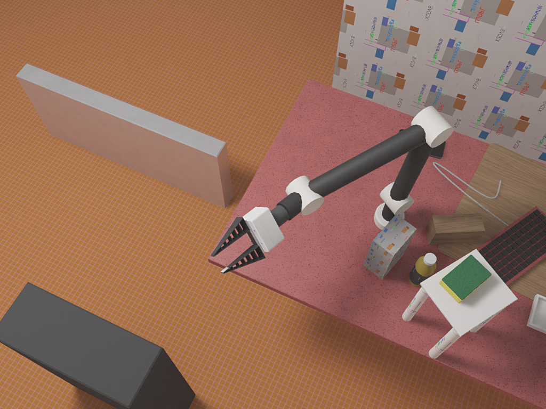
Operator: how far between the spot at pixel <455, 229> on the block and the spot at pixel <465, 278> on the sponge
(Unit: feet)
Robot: That's roughly 1 ft.
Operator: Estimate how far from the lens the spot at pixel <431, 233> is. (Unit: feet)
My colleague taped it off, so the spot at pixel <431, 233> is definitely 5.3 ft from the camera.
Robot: The stated value is 5.3 ft.
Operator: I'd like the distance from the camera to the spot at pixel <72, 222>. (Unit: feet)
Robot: That's 8 ft.
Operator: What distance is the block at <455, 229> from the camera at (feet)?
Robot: The camera is 5.2 ft from the block at <455, 229>.
